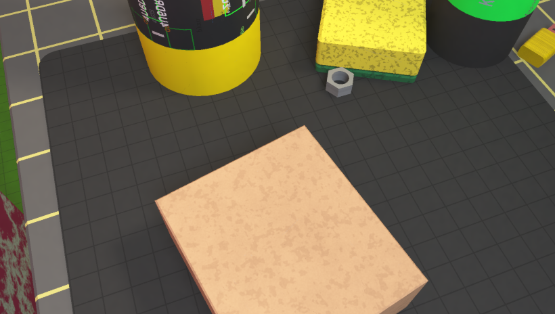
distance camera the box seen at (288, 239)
21.1 cm

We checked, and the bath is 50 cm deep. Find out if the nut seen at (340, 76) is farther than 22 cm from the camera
yes

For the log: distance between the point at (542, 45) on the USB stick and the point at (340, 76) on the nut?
13.5 cm

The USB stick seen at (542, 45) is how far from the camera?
31.9 cm

